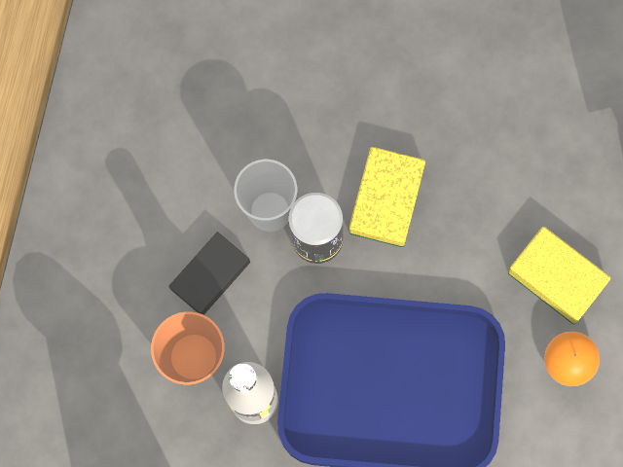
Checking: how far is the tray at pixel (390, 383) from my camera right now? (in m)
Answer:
2
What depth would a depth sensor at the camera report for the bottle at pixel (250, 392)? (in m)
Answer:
1.81
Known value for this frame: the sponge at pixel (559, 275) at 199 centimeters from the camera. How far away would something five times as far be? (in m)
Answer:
9.95
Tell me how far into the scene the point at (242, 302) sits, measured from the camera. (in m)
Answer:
2.03
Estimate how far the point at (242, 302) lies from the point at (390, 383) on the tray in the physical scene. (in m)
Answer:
0.22
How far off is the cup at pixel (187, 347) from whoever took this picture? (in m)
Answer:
2.02
